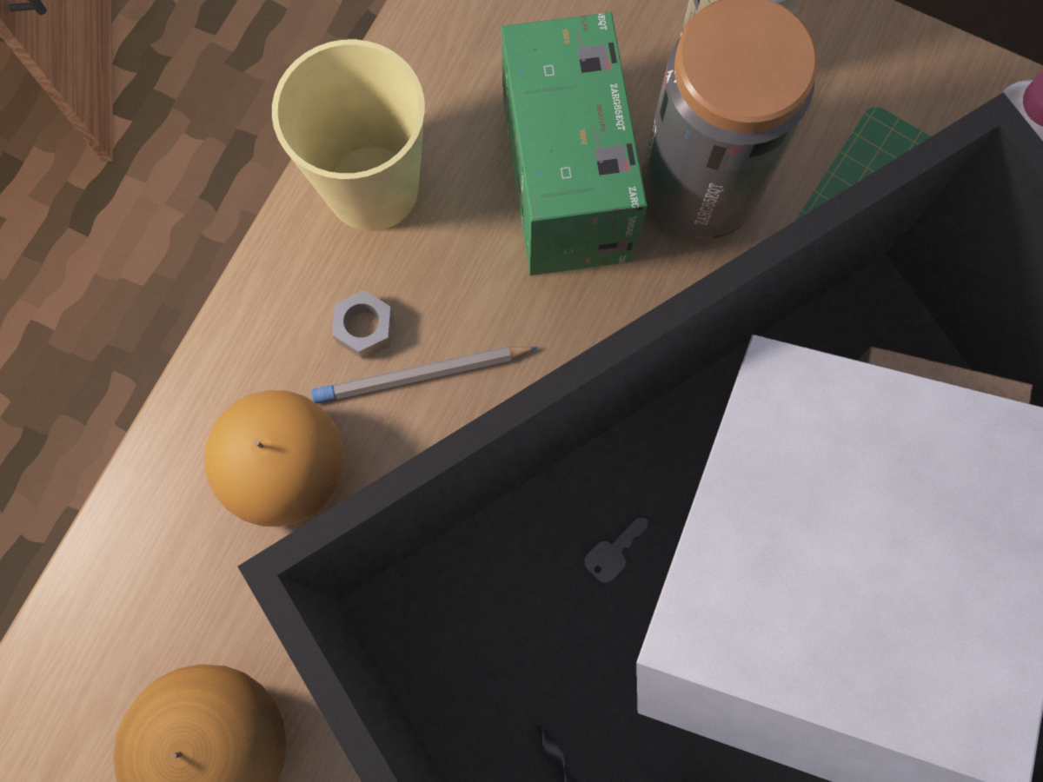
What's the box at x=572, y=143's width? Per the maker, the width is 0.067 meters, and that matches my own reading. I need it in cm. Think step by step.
True size = 6.7 cm (your figure)
There's nothing to calculate: the width is 6.7 cm.
